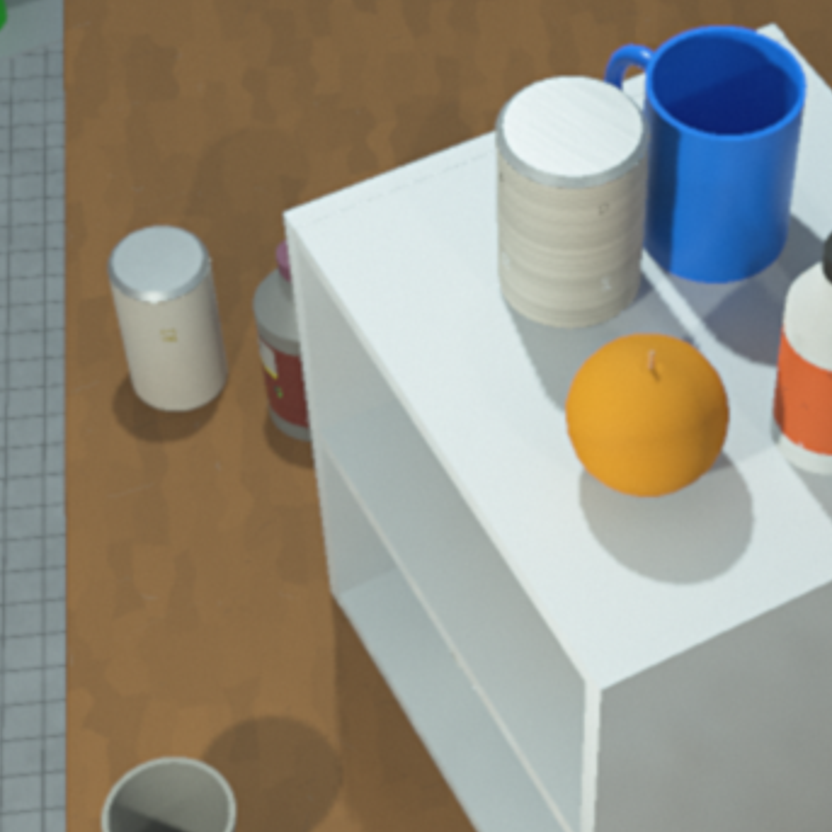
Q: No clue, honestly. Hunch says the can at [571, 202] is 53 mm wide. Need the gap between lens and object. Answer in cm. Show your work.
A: Physical size ≈ 7.0 cm
Opposite edges: (498, 203), (644, 203)
Size in the image = 644 − 498 = 146 px
Focal length ≈ 2300 px
Distance = focal length × physical size / size in the image = 2300 × 7.0 / 146 = 110.3 cm
